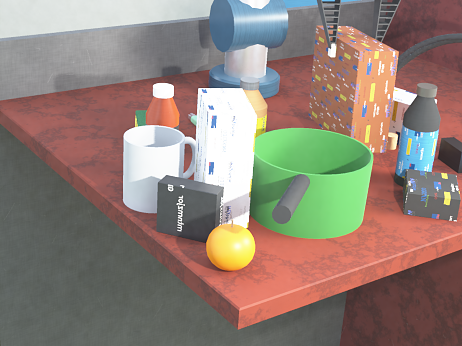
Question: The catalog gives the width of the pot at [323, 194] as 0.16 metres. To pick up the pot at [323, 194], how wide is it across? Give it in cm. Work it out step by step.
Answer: Real size ≈ 16.0 cm (your figure)
So the width is 16.0 cm.
